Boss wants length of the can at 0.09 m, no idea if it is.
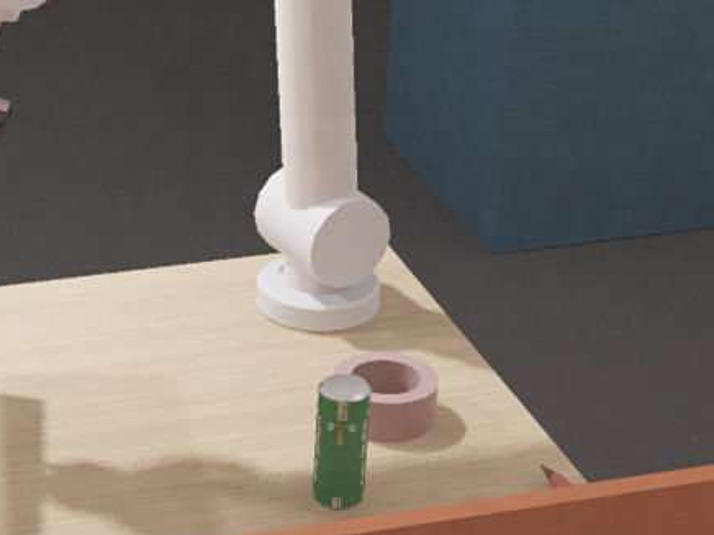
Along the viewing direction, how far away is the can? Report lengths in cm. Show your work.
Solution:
Actual size ≈ 14.1 cm
Edges: (336, 509), (345, 374)
Apparent size = √((345 − 336)² + (509 − 374)²) = 135 px
Focal length ≈ 2690 px
Distance = focal length × actual size / apparent size = 2690 × 14.1 / 135 = 281.0 cm
